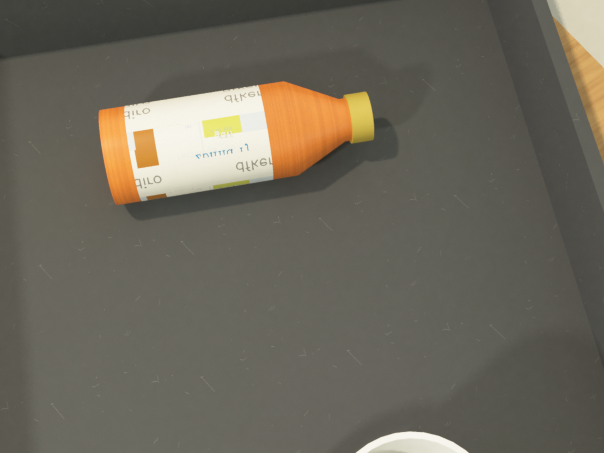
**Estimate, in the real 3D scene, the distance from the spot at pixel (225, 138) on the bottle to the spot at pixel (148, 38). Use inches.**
5.2 in

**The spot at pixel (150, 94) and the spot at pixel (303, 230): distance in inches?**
5.4 in

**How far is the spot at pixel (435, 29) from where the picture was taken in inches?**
26 in

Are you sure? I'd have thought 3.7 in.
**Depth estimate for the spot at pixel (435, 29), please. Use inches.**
26 in

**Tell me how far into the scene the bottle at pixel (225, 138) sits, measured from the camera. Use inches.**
22.2 in

